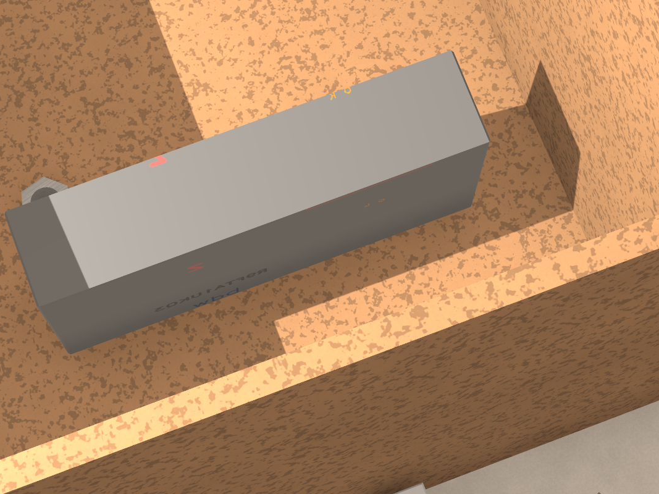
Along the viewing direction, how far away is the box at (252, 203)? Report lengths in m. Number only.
0.71
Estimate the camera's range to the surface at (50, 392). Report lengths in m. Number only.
0.784
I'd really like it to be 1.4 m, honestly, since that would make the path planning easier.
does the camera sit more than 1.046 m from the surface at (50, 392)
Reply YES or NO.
NO
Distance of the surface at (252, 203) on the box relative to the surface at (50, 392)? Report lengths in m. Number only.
0.135
